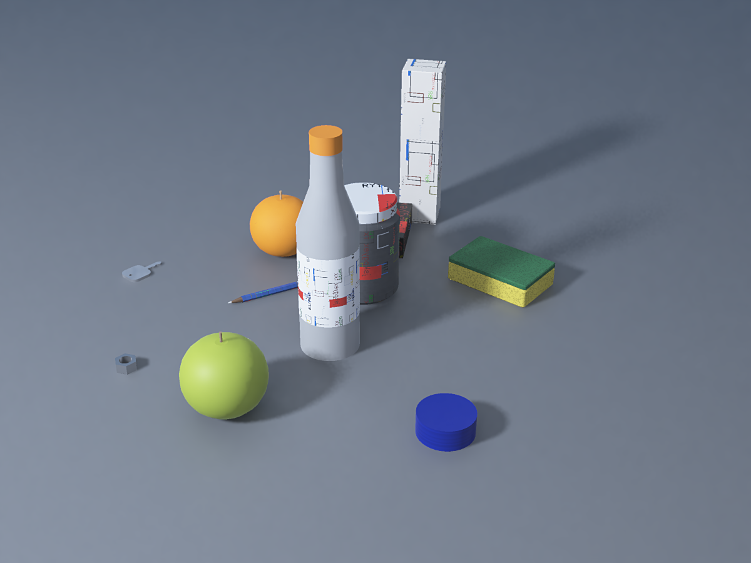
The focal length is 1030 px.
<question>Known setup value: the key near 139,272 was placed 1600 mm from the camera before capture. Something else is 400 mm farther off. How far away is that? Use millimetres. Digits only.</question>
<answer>2000</answer>
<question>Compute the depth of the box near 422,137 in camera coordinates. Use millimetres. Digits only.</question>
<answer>1671</answer>
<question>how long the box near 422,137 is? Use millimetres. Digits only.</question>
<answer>276</answer>
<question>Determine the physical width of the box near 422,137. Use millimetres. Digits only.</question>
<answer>69</answer>
